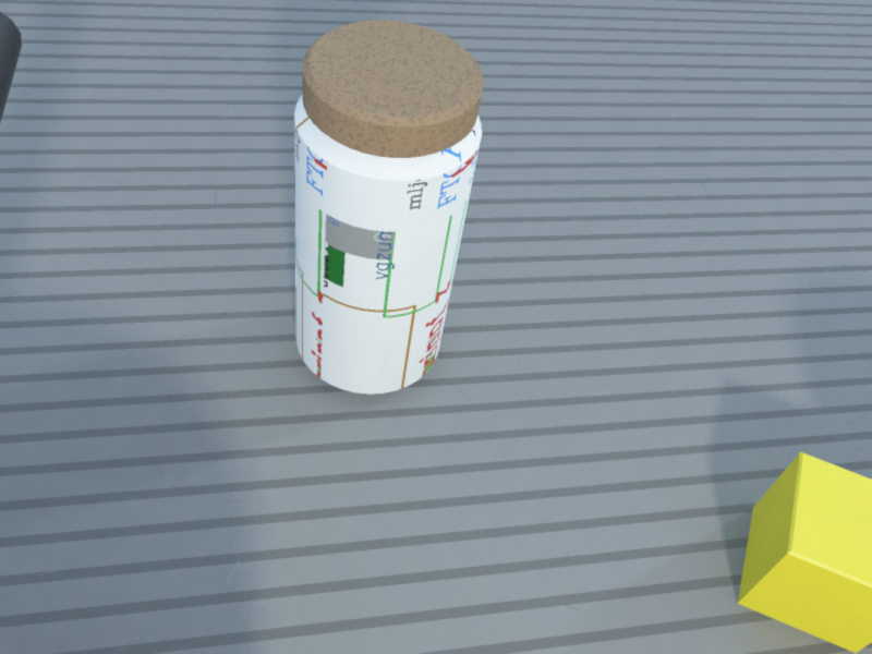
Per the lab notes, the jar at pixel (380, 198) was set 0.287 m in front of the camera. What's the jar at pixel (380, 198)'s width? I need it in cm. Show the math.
Depth ≈ 28.7 cm (from the question)
Opposite edges: (295, 204), (465, 208)
Size in the image = √((465 − 295)² + (208 − 204)²) = 170 px
Focal length ≈ 840 px
Actual size = depth × size in the image / focal length = 28.7 × 170 / 840 = 5.8 cm
